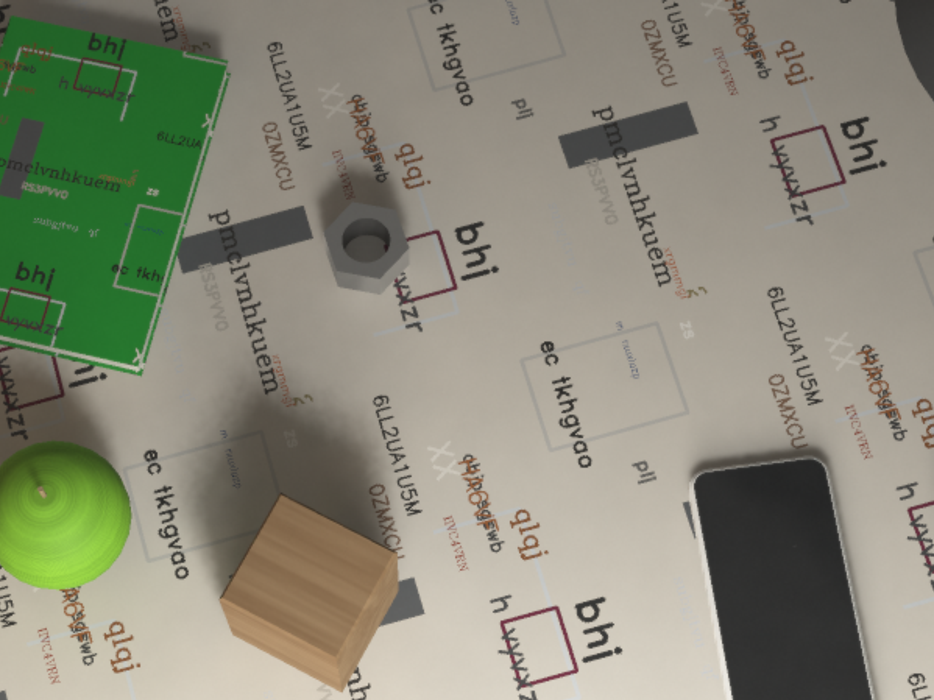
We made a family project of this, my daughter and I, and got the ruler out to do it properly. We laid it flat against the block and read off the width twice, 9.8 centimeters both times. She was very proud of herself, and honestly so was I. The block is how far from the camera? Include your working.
Actual span ≈ 9.8 cm (from the question)
Edges: (243, 556), (378, 627)
Span in the image = √((378 − 243)² + (627 − 556)²) = 153 px
Focal length ≈ 1960 px
Depth = focal length × actual span ÷ span in the image = 1960 × 9.8 ÷ 153 = 125.5 cm
